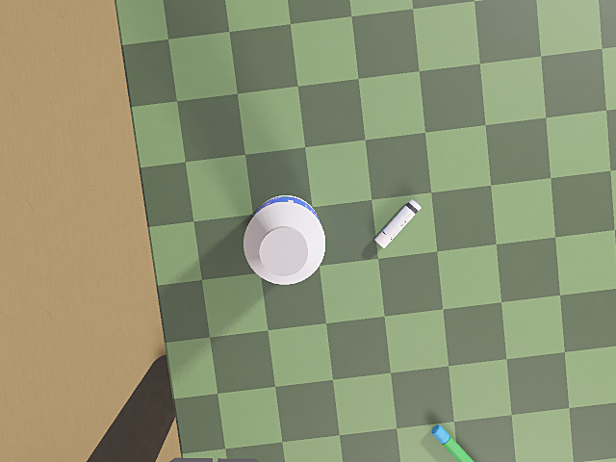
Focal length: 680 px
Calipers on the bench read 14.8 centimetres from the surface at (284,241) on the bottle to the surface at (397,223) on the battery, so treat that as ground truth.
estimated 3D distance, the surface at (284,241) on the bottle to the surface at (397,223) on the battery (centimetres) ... 14.8
